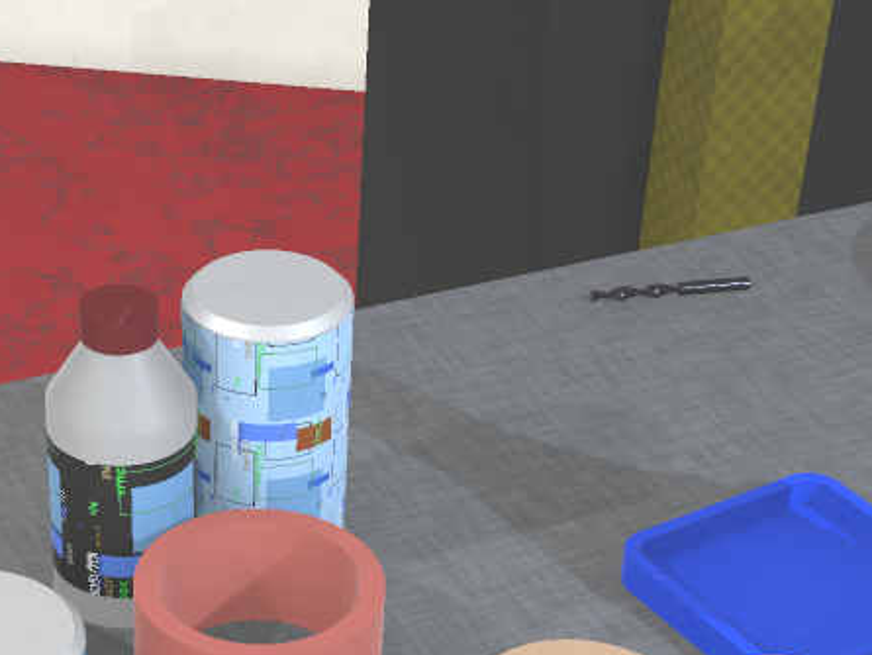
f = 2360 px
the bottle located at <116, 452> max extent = 13.6 centimeters.
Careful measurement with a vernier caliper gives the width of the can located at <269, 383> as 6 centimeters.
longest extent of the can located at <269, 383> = 9.9 centimeters.
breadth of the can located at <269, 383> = 6 centimeters.
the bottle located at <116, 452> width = 5.7 centimeters.
